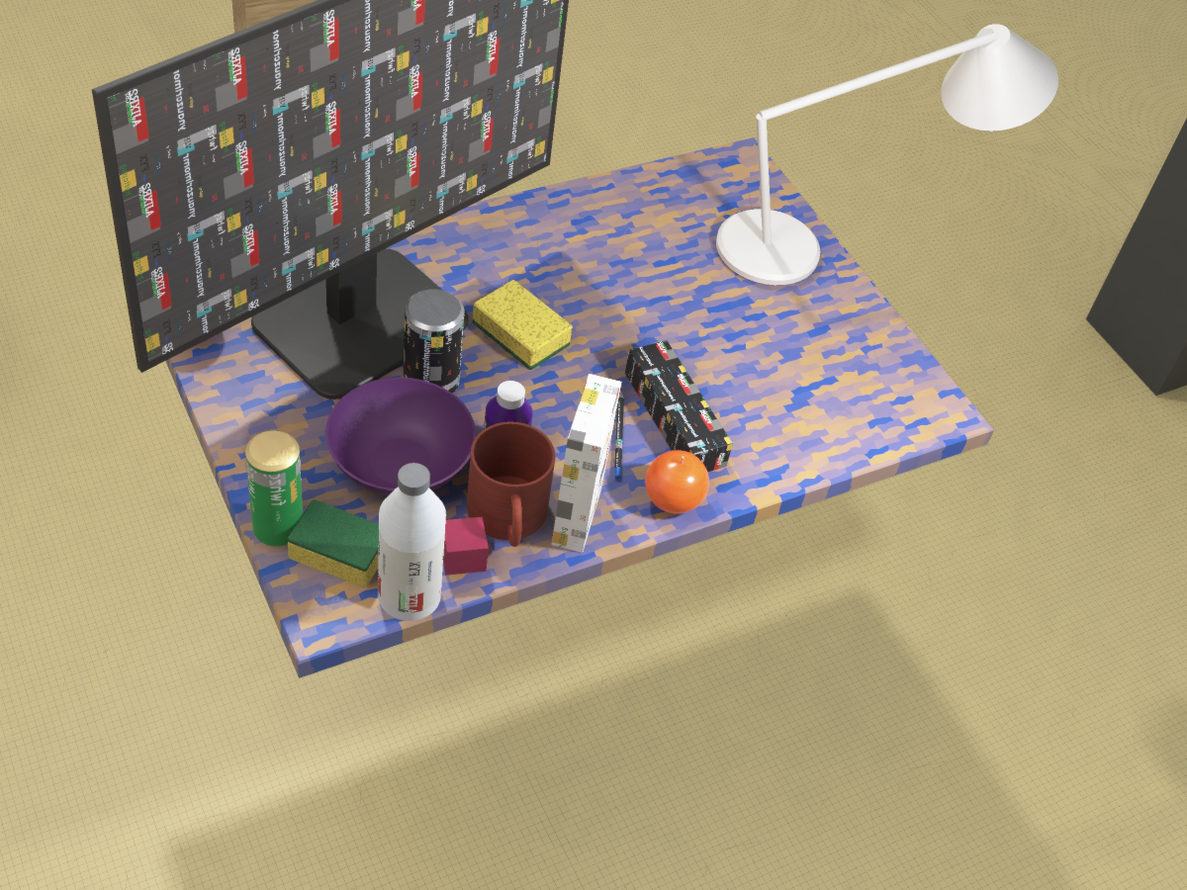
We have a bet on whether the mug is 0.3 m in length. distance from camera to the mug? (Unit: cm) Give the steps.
Real size ≈ 12.7 cm
Edge pixels: (505, 539), (515, 422)
Size in pixels = √((515 − 505)² + (539 − 422)²) = 117 px
Focal length ≈ 1530 px
Distance = focal length × real size / size in pixels = 1530 × 12.7 / 117 = 166.1 cm
